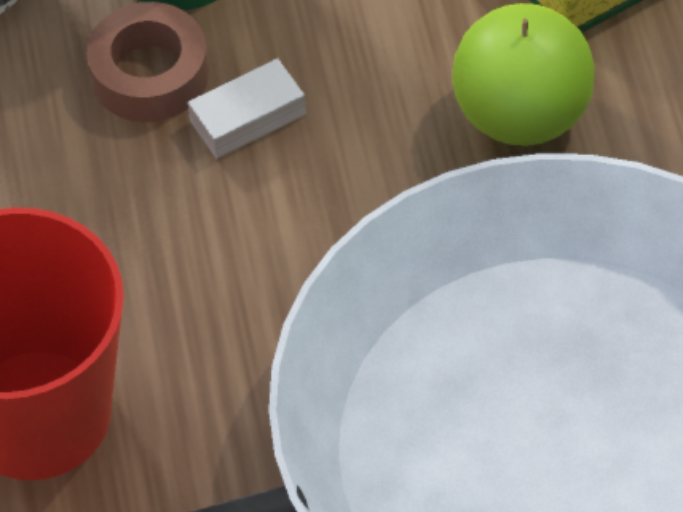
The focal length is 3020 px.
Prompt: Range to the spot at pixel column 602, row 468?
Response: Roughly 1.25m

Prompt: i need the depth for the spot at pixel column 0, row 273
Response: Roughly 1.25m

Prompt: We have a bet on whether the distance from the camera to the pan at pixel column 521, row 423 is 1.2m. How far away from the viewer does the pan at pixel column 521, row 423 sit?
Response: Roughly 1.27m

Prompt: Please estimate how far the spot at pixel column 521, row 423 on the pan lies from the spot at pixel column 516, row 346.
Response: Roughly 0.04m

